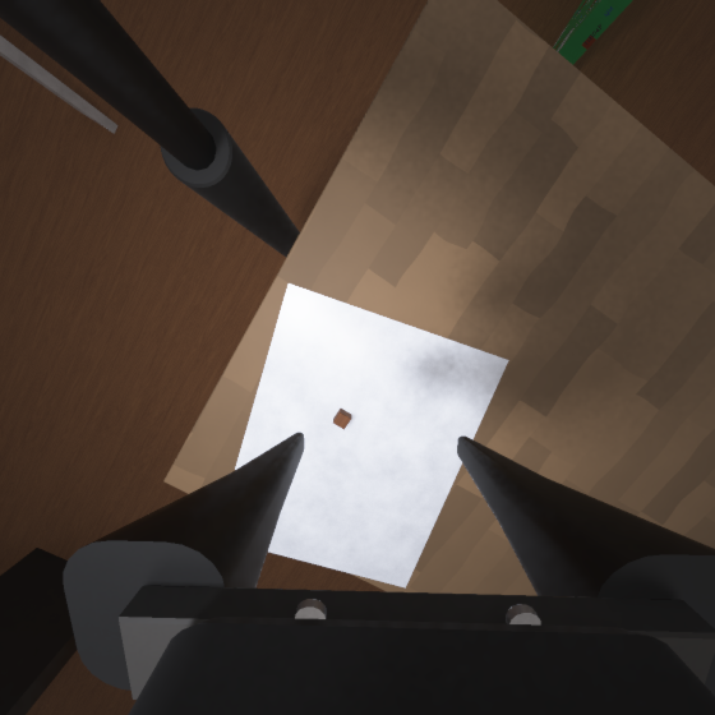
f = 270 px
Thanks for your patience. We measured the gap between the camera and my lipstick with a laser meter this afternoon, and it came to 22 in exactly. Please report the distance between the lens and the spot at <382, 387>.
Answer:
Approximately 16.9 in.
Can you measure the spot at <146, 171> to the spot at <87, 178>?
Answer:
My estimate is 9.9 in.
